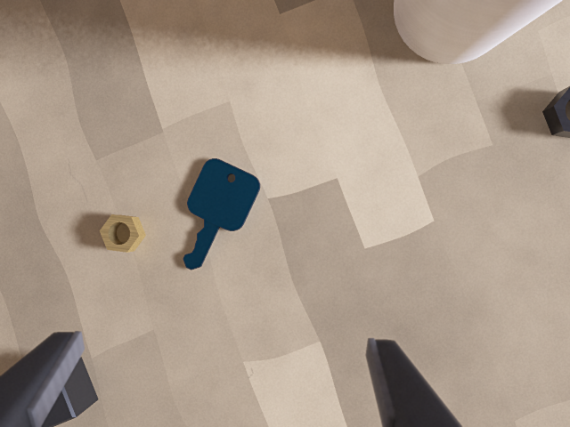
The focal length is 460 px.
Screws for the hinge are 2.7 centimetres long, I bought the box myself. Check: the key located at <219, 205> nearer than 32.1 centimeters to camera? yes
